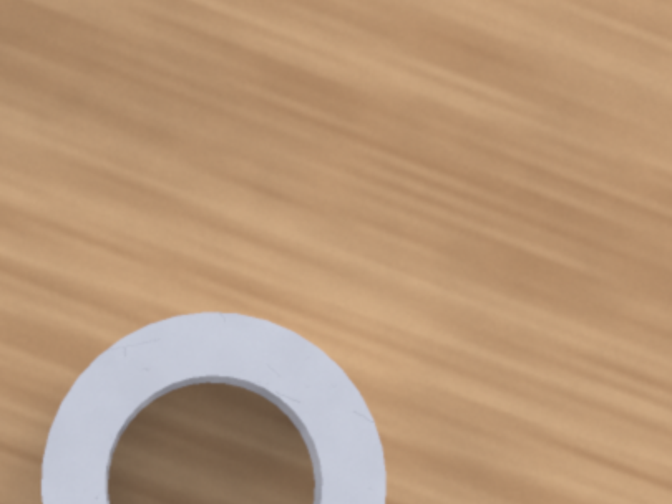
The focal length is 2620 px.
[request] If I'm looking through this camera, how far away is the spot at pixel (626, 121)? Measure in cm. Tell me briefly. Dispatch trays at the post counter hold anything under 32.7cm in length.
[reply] The scene depth at the spot at pixel (626, 121) is 41.2cm.
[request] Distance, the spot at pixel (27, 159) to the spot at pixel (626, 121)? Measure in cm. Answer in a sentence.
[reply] Between the spot at pixel (27, 159) and the spot at pixel (626, 121), the distance is 9.3cm.
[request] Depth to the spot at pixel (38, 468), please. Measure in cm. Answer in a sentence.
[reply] The distance between the lens and the spot at pixel (38, 468) is 40cm.
